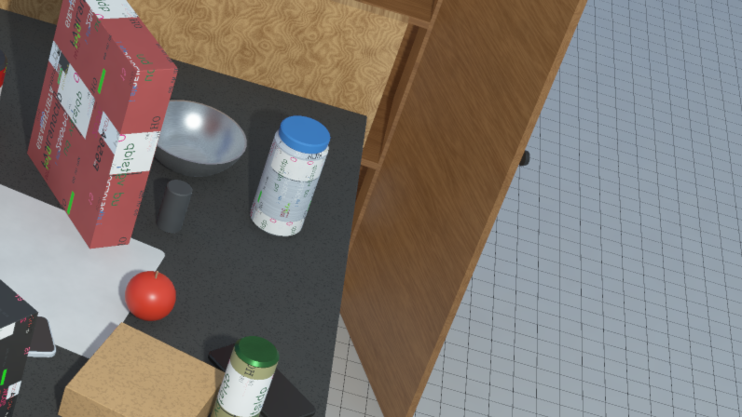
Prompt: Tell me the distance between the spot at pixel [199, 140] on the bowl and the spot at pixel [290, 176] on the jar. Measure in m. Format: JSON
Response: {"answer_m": 0.22}

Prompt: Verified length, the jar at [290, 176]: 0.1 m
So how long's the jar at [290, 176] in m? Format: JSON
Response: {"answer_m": 0.1}

